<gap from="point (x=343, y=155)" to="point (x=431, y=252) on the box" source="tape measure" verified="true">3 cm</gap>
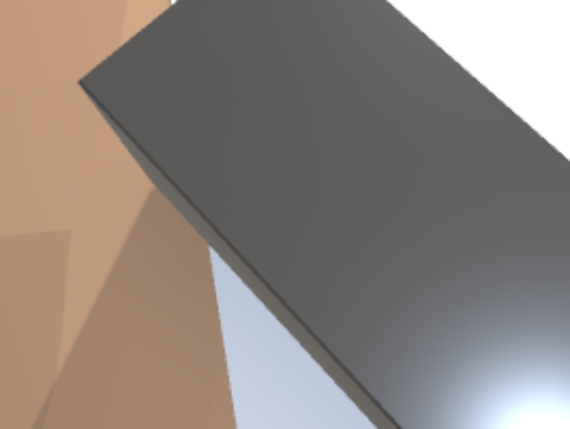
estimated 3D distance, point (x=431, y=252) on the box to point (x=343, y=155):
3 cm
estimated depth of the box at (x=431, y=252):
16 cm
